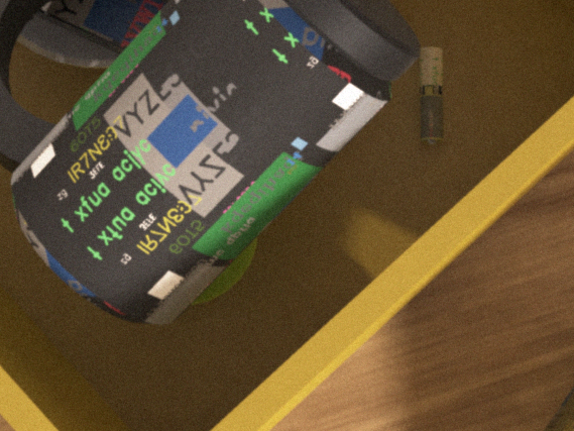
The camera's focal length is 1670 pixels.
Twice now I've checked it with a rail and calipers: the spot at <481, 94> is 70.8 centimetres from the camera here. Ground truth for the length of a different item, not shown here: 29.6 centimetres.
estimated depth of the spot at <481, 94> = 70.8 centimetres
